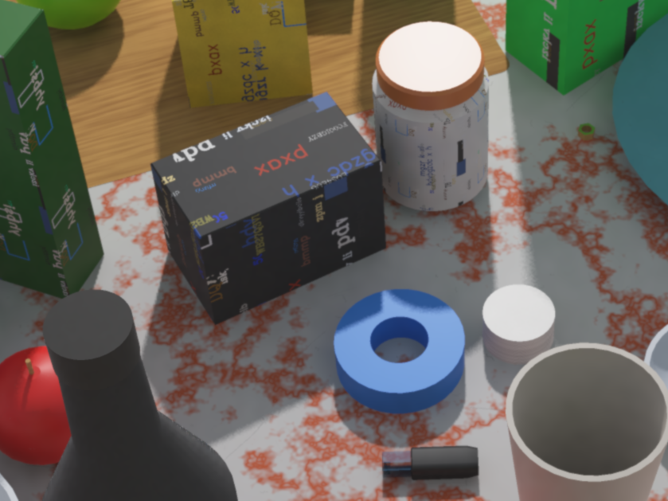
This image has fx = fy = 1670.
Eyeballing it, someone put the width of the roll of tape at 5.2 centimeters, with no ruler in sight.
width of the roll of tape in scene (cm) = 7
